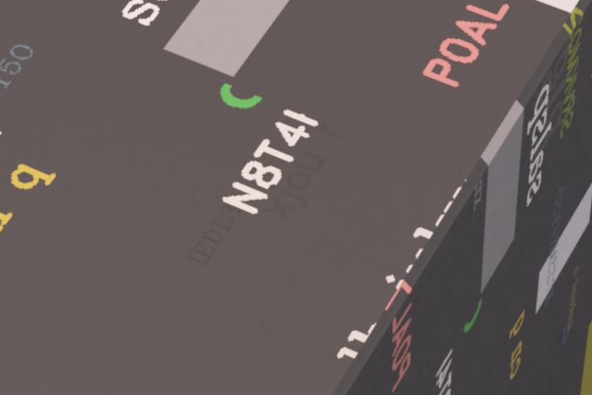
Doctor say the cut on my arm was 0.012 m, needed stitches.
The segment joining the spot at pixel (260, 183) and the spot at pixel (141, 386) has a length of 0.023 m.
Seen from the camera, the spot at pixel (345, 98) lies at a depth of 0.214 m.
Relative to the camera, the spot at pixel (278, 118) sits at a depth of 0.213 m.
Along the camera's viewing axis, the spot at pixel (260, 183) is 0.208 m out.
